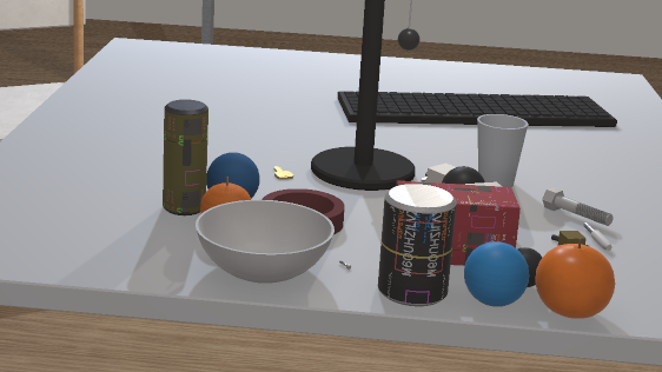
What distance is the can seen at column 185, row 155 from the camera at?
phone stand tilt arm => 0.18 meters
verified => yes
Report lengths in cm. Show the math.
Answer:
Real span ≈ 5.1 cm
Edge pixels: (164, 157), (207, 158)
Span in pixels = √((207 - 164)² + (158 - 157)²) = 43 px
Focal length ≈ 1120 px
Depth = focal length · real span / span in pixels = 1120 · 5.1 / 43 = 132.8 cm
